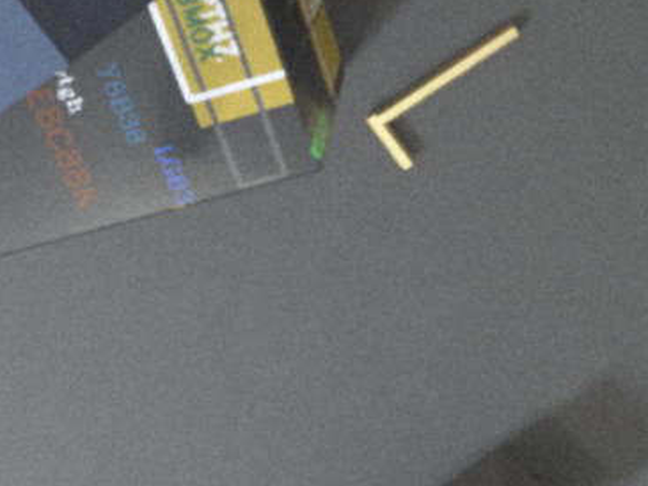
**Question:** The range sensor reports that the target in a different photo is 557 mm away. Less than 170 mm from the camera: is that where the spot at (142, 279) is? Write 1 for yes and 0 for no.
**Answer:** 0

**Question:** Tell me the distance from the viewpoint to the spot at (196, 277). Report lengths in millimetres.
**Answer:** About 234 mm.

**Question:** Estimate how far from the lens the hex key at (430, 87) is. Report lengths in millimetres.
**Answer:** About 200 mm.

